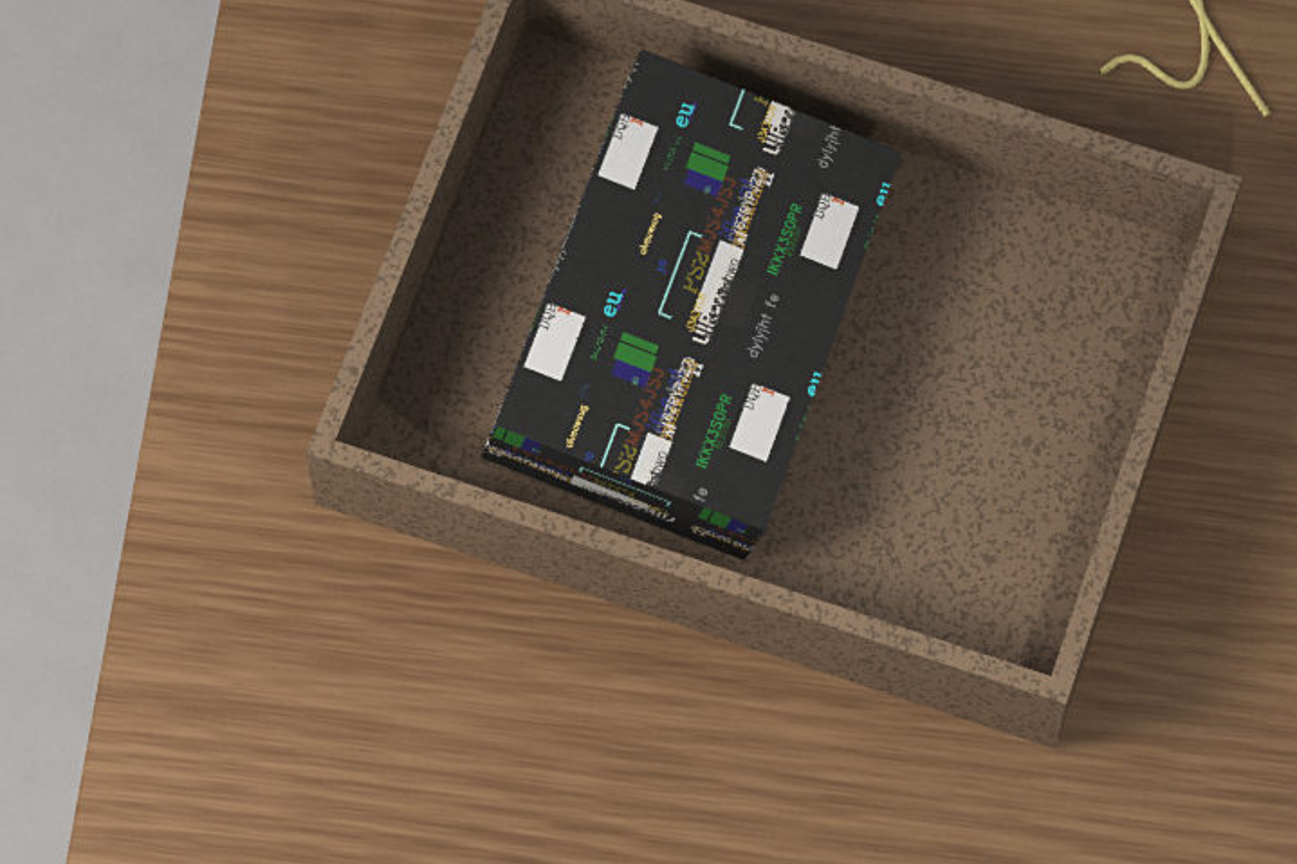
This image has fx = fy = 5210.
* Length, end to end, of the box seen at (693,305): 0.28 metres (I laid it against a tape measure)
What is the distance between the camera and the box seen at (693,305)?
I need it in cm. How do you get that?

Real size = 28.0 cm (from the question)
Opposite edges: (616, 509), (774, 102)
Size in pixels = sqrt((774 - 616)^2 + (509 - 102)^2) = 437 px
Depth = focal length * real size / size in pixels = 5210 * 28.0 / 437 = 333.8 cm
